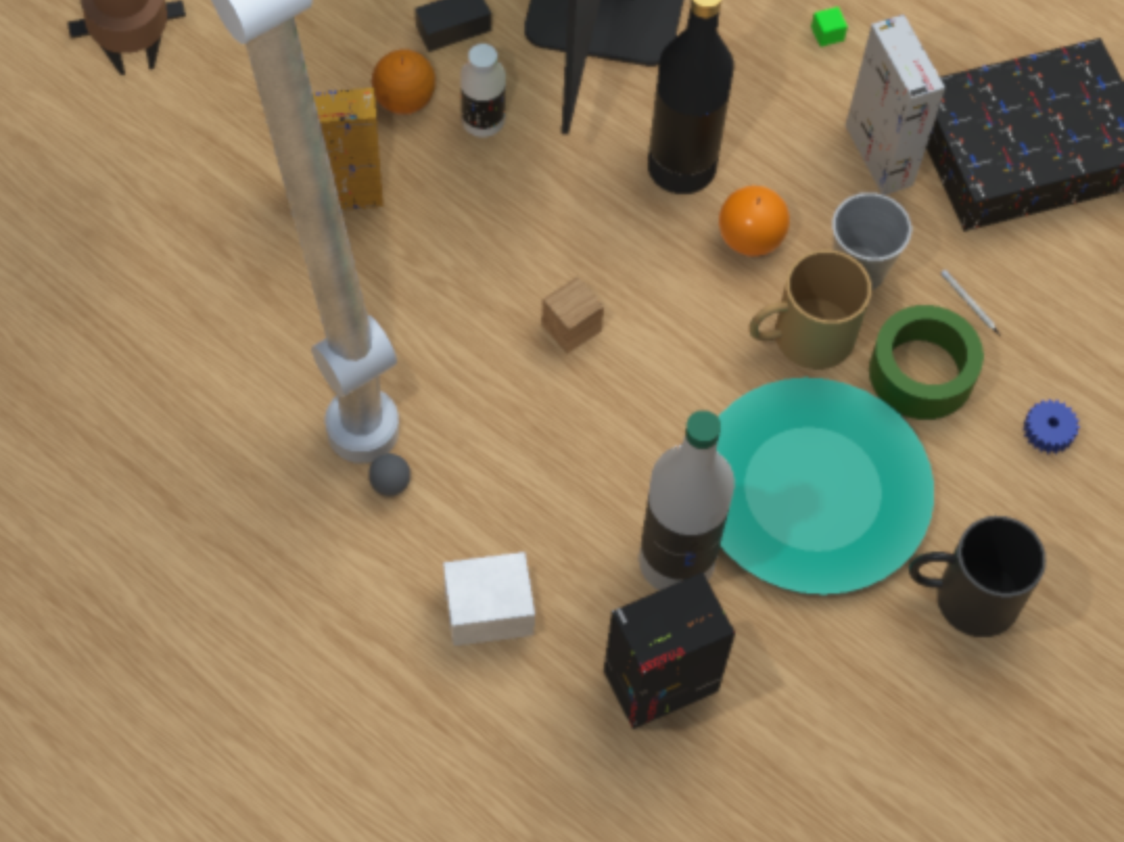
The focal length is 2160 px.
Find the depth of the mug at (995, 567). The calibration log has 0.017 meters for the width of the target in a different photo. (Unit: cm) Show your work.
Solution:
True size ≈ 11.9 cm
Opposite edges: (941, 610), (1034, 533)
Apparent size = √((1034 - 941)² + (610 - 533)²) = 121 px
Distance = focal length × true size / apparent size = 2160 × 11.9 / 121 = 212.4 cm
